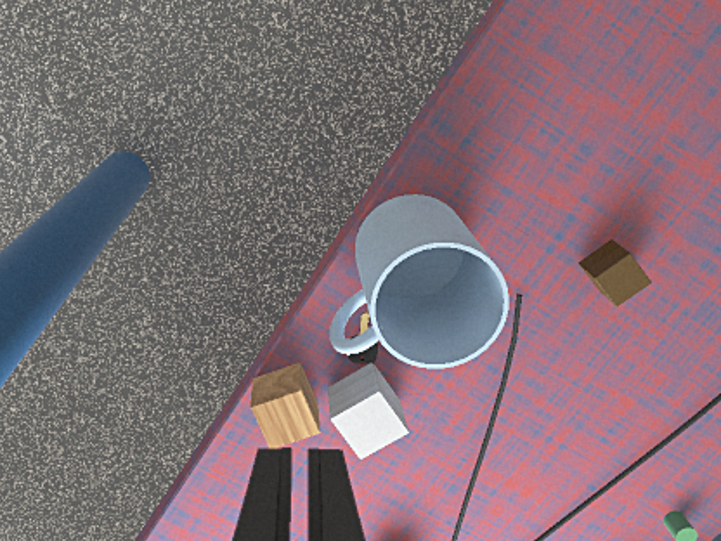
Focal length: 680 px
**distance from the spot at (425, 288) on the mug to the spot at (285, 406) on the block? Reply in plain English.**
I'd say 14 cm.

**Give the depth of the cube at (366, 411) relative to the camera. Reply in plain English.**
About 53 cm.

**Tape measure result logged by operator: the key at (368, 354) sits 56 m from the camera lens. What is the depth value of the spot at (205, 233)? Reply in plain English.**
Roughly 123.5 cm from the viewpoint.

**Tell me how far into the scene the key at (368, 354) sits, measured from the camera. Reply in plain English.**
It looks closer to 55.8 cm, so I'd double-check that 56 m.

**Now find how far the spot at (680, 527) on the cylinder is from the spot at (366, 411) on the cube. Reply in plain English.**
About 30.6 cm.

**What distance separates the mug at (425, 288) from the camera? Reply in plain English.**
Roughly 54 cm.

